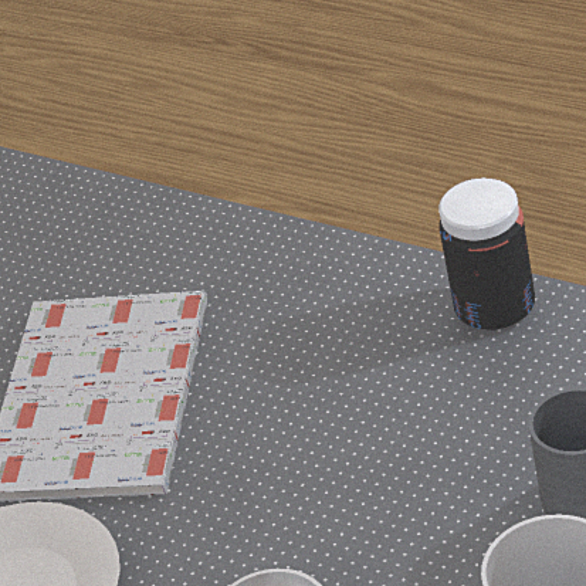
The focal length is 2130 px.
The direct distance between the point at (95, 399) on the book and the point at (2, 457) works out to 0.1 m.
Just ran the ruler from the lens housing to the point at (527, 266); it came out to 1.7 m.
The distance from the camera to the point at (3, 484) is 1.7 m.
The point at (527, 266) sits 1.7 m from the camera.
